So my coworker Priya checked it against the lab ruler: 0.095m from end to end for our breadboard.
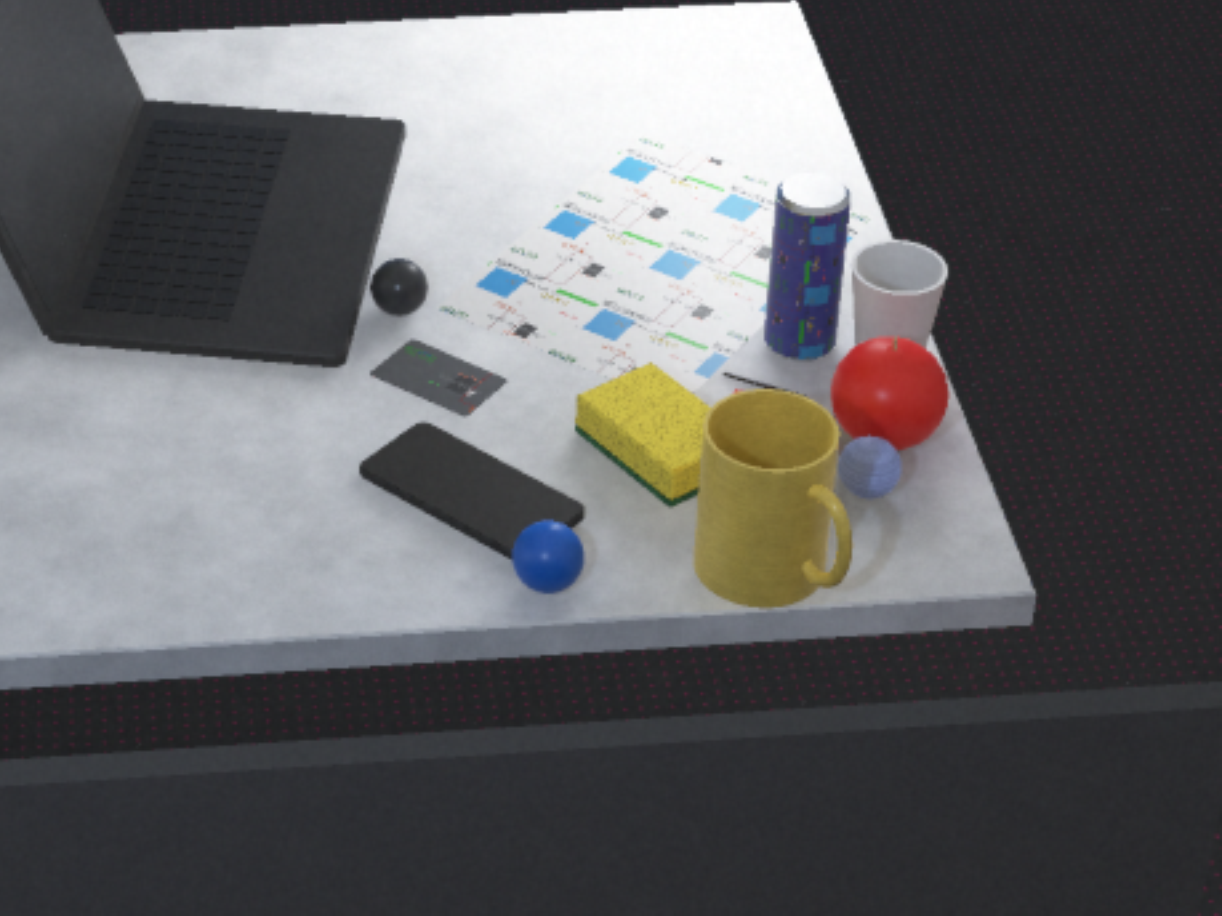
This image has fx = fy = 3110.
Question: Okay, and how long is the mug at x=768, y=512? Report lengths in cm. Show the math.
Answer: Distance ≈ 203.6 cm
Edge pixels: (772, 390), (772, 605)
Size in the image = 605 - 390 = 215 px
Real size = distance × size in the image / focal length = 203.6 × 215 / 3110 = 14.1 cm
